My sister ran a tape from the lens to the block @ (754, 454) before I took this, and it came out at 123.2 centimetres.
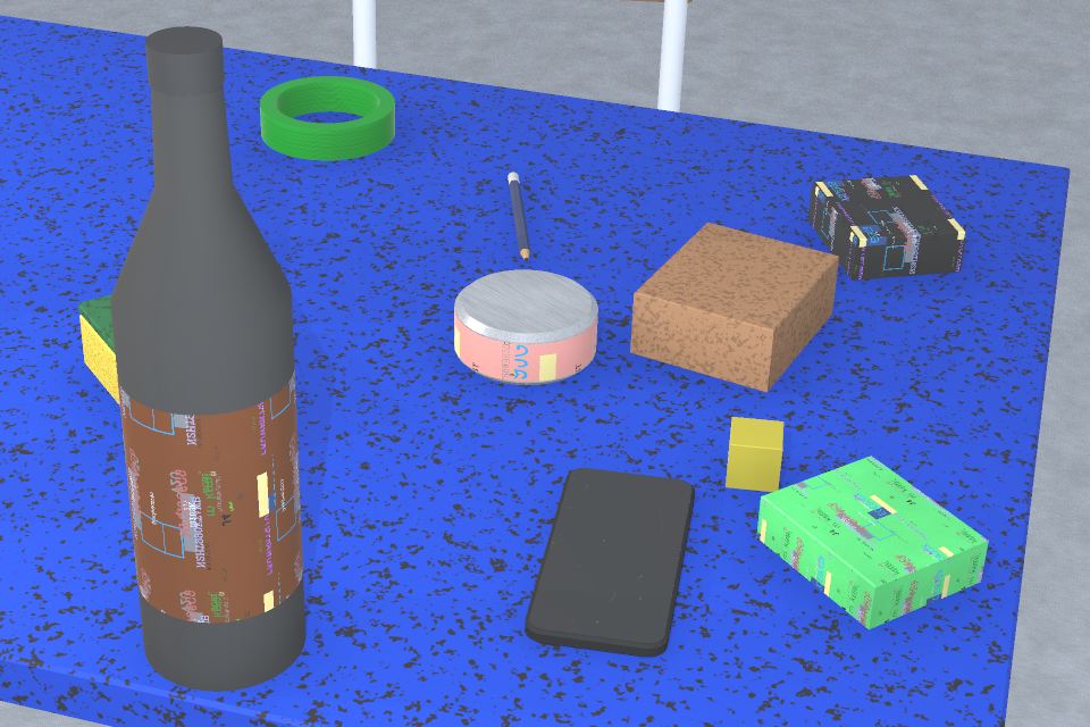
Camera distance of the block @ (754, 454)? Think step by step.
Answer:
Depth = 123.2 cm (your figure)
Answer: 123.2 cm
